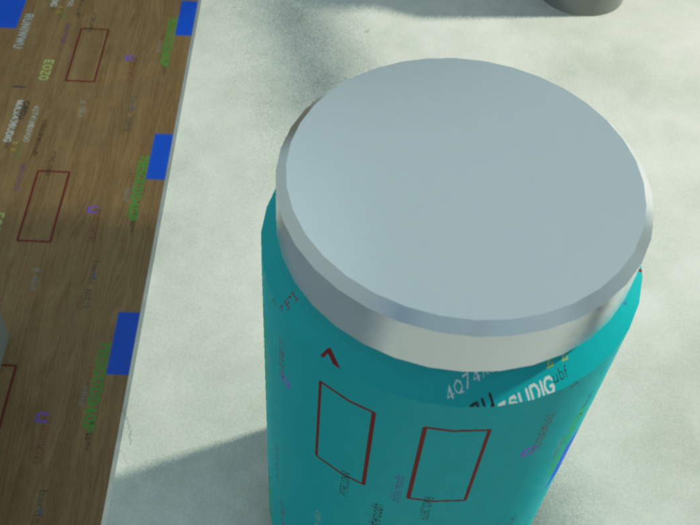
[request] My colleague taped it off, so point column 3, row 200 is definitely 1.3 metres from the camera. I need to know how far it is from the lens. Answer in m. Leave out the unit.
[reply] 1.3
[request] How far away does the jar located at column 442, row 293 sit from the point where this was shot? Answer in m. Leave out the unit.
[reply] 0.163
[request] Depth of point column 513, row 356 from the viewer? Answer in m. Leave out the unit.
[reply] 0.166
